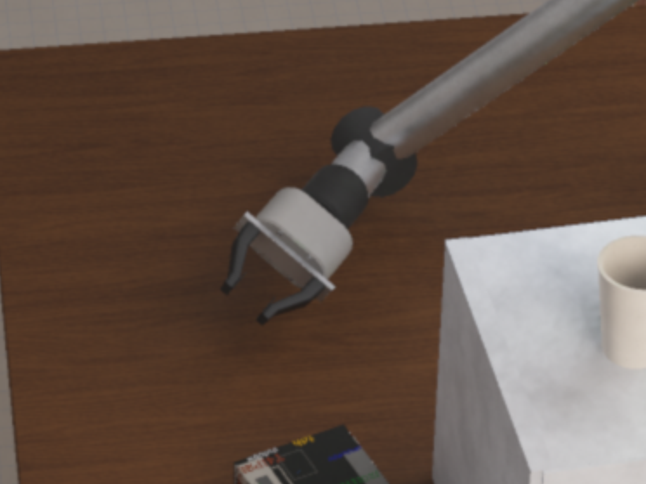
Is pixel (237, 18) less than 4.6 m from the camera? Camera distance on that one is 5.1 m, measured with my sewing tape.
No.

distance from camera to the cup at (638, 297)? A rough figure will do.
2.8 m.

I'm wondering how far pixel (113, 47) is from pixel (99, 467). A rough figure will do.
0.7 m.

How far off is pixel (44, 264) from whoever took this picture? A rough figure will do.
3.4 m.

